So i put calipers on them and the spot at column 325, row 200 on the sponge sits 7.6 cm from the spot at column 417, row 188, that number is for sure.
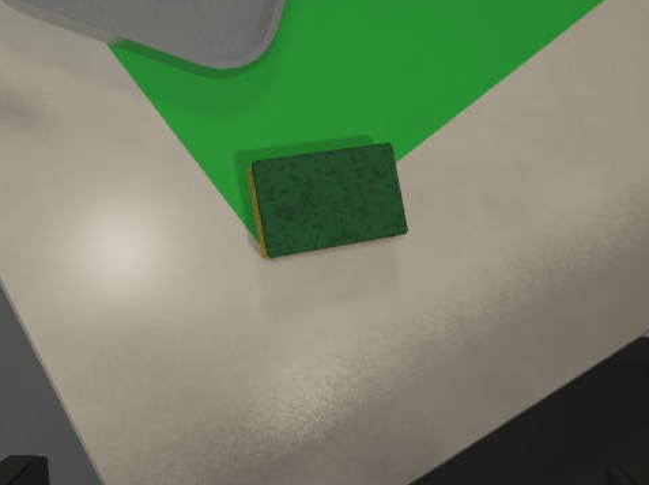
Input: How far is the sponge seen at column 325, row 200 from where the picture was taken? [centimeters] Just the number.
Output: 39.3
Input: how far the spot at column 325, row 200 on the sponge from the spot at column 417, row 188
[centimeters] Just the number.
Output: 7.6
